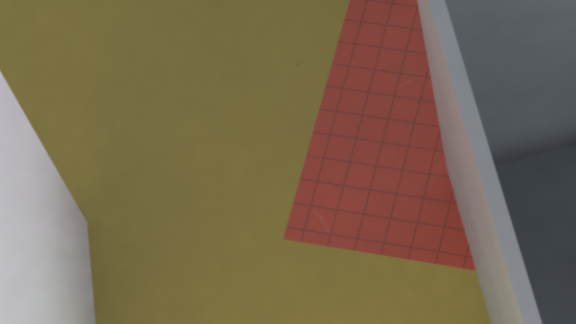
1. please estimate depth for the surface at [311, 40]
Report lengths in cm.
96.9
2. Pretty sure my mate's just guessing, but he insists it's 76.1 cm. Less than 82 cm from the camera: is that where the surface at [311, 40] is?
no
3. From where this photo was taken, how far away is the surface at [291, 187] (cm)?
93
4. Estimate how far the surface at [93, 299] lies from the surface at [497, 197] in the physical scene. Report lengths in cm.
31.2
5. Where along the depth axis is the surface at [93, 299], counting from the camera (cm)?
91.8
